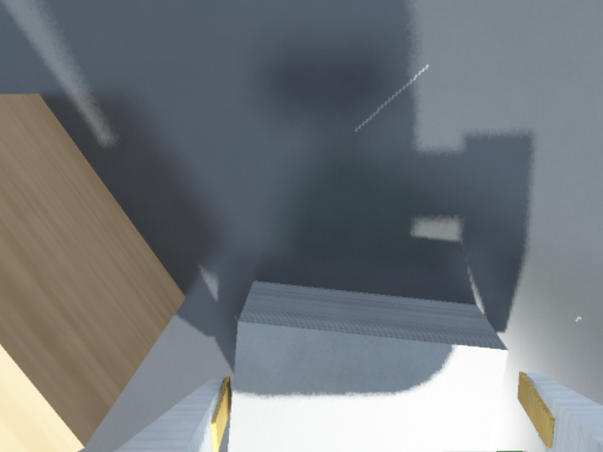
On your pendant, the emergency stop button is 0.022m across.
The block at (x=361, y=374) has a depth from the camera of 0.119m.
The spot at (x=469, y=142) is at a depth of 0.131m.
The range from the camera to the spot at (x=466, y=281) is 0.139m.
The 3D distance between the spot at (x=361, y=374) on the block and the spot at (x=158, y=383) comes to 0.062m.
